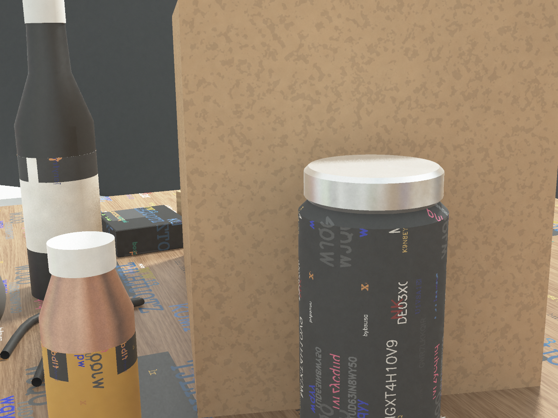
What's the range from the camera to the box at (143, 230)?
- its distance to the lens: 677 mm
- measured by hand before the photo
677 mm.
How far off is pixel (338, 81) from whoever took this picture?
356 mm.
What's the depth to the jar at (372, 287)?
290 mm.
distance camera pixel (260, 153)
358 mm.
